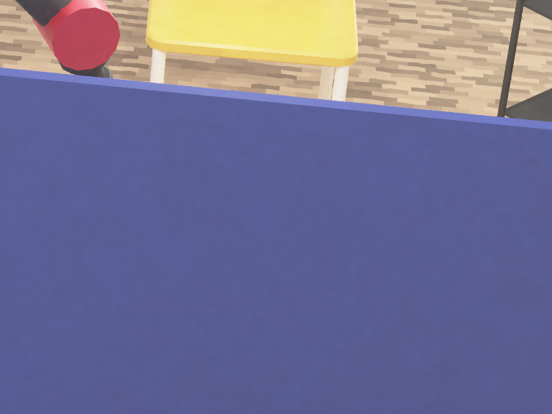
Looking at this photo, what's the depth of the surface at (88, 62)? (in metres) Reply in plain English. Along the camera's viewing axis, the surface at (88, 62) is 3.44 m out.
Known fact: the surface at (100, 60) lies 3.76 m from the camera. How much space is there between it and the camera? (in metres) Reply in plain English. The depth at the surface at (100, 60) is 3.76 m.
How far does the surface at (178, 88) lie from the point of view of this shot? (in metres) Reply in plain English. The distance from the camera to the surface at (178, 88) is 3.24 m.
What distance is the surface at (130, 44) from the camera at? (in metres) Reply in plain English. The distance from the camera to the surface at (130, 44) is 6.3 m.
